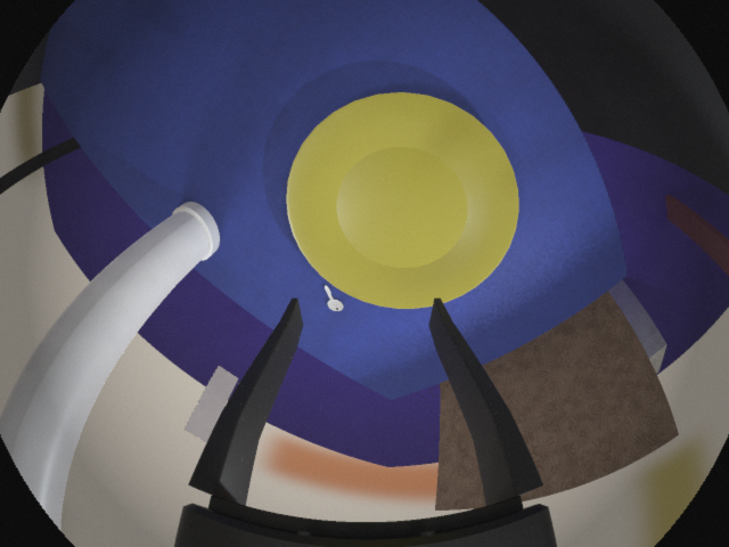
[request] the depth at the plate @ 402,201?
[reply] The camera depth at the plate @ 402,201 is 23.9 centimetres.
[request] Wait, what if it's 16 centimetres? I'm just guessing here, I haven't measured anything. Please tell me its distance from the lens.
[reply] The camera is separated from the plate @ 402,201 by 23.9 centimetres.
